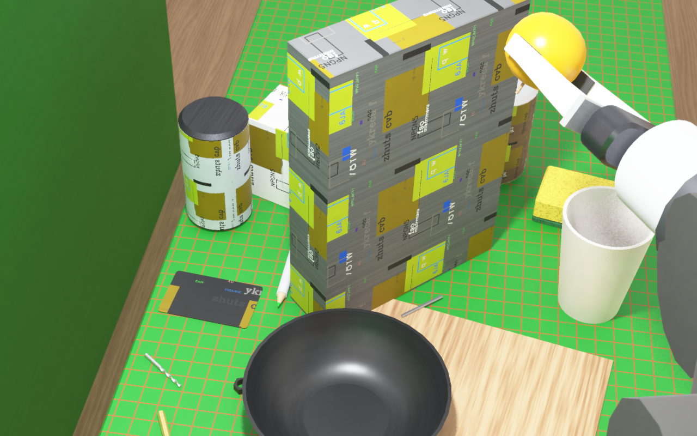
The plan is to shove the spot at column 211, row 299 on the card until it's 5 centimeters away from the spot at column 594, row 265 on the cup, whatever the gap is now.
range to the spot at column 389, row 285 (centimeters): 102.2
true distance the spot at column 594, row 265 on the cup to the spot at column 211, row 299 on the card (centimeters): 35
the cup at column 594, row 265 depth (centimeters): 96.4
